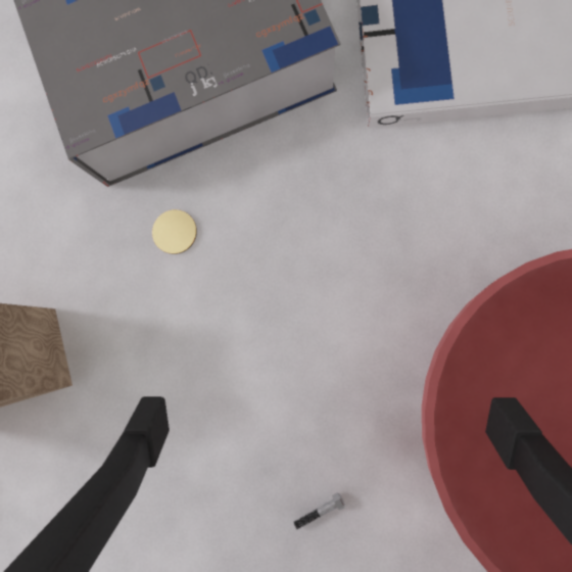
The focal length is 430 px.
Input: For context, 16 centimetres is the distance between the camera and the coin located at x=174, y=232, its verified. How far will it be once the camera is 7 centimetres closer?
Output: 9 centimetres
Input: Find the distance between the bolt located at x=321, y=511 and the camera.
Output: ~14.3 centimetres
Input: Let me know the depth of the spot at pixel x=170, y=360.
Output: ~15.6 centimetres
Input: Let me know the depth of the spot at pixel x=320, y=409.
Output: ~15 centimetres
